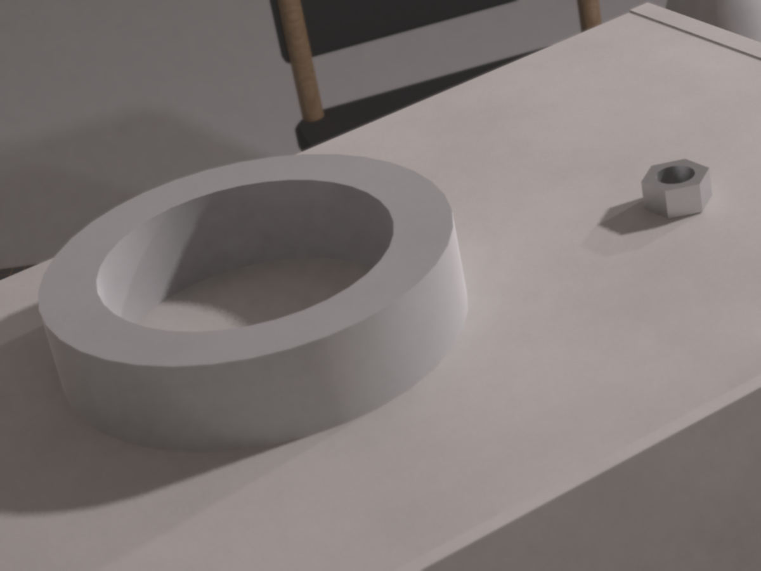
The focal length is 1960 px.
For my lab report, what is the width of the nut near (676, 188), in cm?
It measures about 1.8 cm.
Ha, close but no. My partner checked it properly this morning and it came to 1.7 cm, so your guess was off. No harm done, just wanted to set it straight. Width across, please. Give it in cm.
1.7 cm wide.
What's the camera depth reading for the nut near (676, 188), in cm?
That's 48.6 cm.
